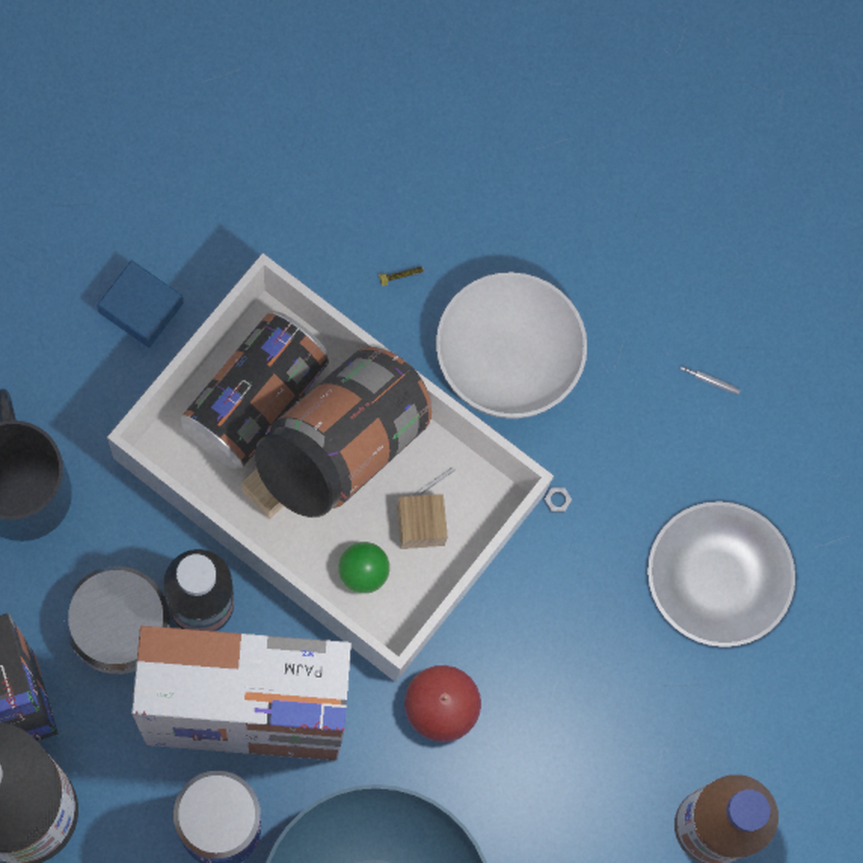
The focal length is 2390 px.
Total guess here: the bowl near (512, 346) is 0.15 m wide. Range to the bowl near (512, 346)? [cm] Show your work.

True span: about 12.3 cm
Opposite edges: (458, 292), (563, 397)
Span in pixels = sqrt((563 - 458)^2 + (397 - 292)^2) = 148 px
Depth = focal length * true span / span in pixels = 2390 * 12.3 / 148 = 198.6 cm
